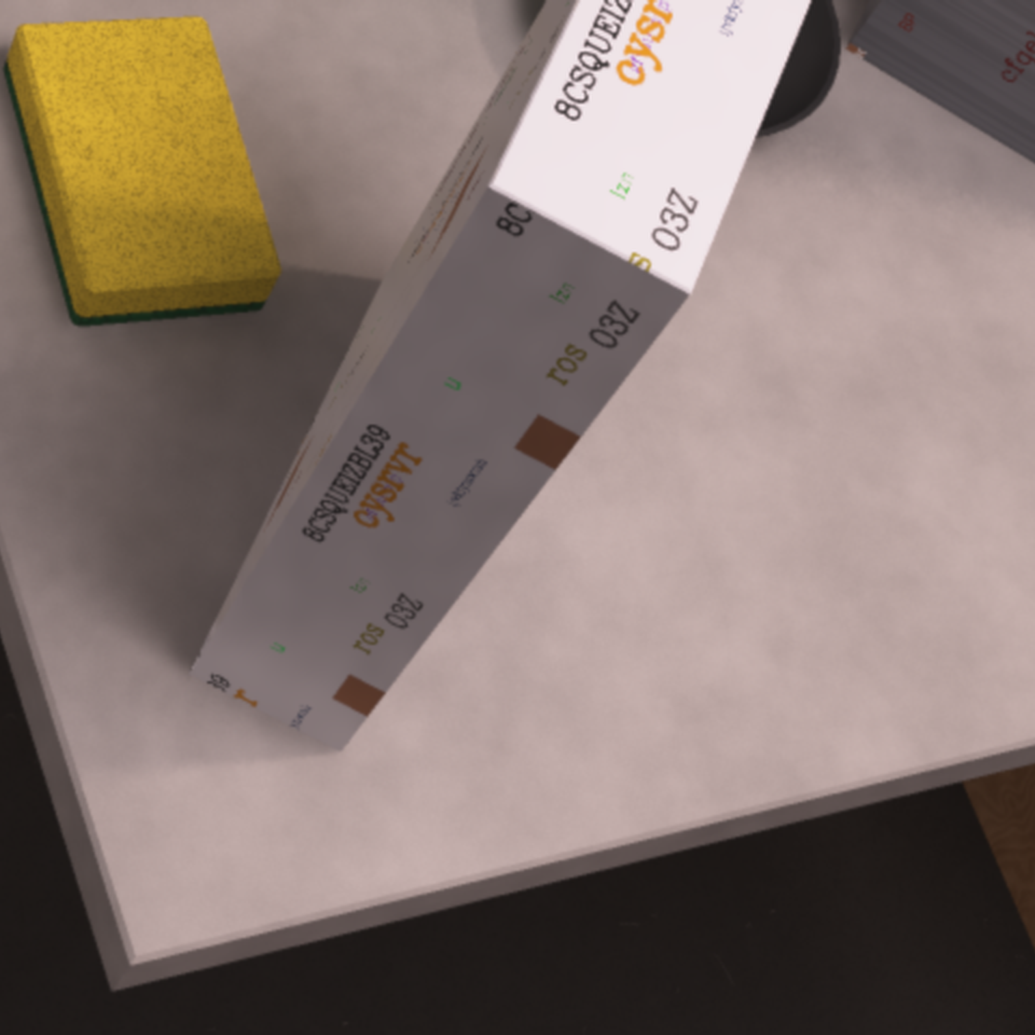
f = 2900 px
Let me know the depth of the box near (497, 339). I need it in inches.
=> 30.3 inches
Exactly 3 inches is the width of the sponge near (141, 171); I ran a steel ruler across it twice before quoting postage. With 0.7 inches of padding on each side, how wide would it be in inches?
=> 4.4 inches
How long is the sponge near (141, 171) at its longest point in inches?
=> 4.5 inches
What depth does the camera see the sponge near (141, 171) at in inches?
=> 40.1 inches
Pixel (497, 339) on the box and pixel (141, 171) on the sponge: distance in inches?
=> 11.4 inches
